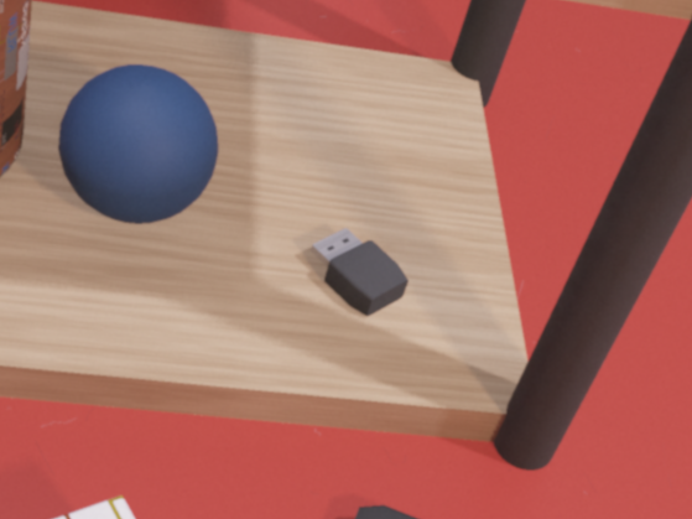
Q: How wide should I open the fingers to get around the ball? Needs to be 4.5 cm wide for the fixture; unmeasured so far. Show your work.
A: Depth ≈ 39.6 cm
Endpoints: (58, 144), (217, 144)
Size in pixels = 217 - 58 = 159 px
Focal length ≈ 1410 px
Physical size = depth × size in pixels / focal length = 39.6 × 159 / 1410 = 4.5 cm
